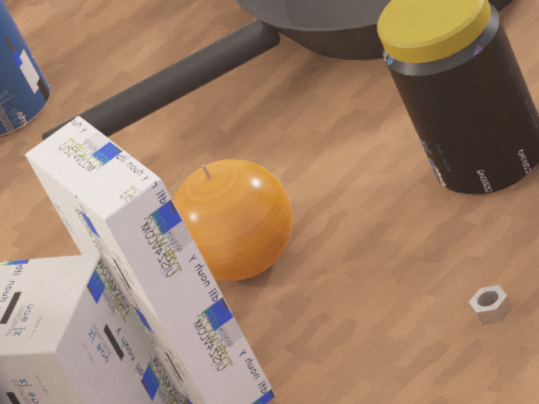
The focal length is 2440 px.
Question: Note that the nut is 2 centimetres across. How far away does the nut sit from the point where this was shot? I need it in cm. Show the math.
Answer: True size = 2.0 cm (given)
Edges: (473, 312), (507, 297)
Size in pixels = sqrt((507 - 473)^2 + (312 - 297)^2) = 37 px
Distance from the camera = focal length * true size / size in pixels = 2440 * 2.0 / 37 = 131.9 cm
